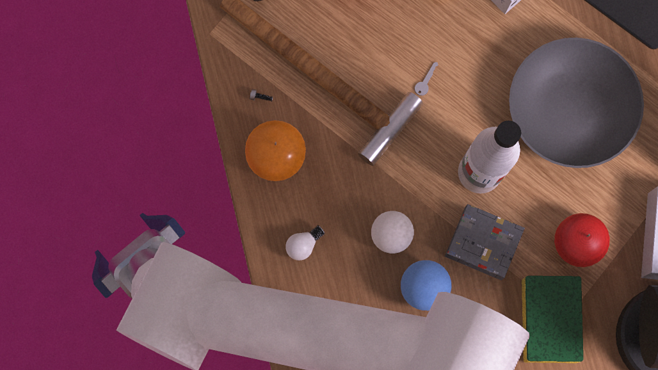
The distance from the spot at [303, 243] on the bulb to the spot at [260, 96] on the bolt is 22 cm.
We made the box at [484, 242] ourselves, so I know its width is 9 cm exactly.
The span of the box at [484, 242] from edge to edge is 9 cm.
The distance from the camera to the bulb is 205 cm.
